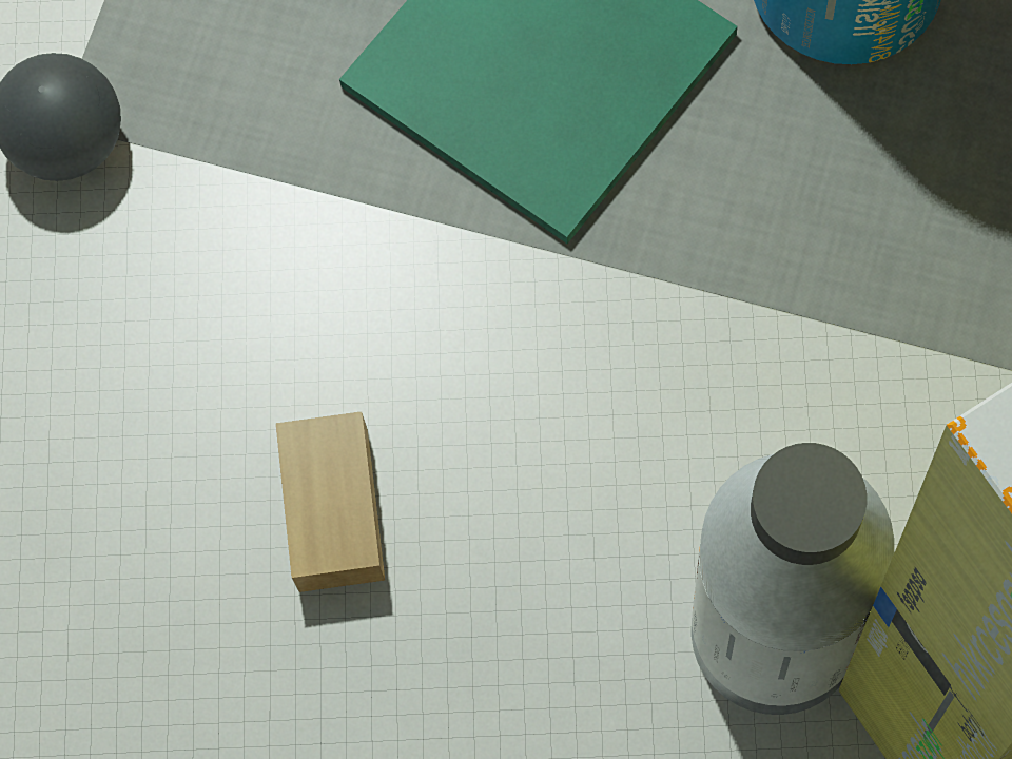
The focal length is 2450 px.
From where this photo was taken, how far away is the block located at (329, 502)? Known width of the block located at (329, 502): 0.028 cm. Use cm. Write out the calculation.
0.028 cm can't be right, so I'll go by the picture.
Physical size ≈ 2.8 cm
Endpoints: (285, 507), (374, 496)
Size in the image = sqrt((374 - 285)^2 + (507 - 496)^2) = 90 px
Distance from the camera = focal length * physical size / size in the image = 2450 * 2.8 / 90 = 76.2 cm
